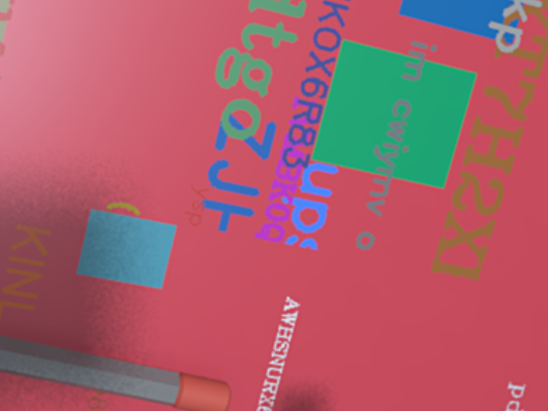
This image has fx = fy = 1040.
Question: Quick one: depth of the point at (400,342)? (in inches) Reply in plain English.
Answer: The depth of the point at (400,342) is 10.5 inches.

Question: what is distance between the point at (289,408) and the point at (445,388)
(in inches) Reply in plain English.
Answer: In the real scene, the point at (289,408) and the point at (445,388) are separated by 1.7 inches, point to point.

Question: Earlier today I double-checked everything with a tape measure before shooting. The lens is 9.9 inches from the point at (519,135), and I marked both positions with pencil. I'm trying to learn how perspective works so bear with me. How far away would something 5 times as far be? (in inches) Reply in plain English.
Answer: It works out to 49.5 inches.

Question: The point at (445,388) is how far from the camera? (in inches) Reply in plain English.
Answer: The scene depth at the point at (445,388) is 10.2 inches.

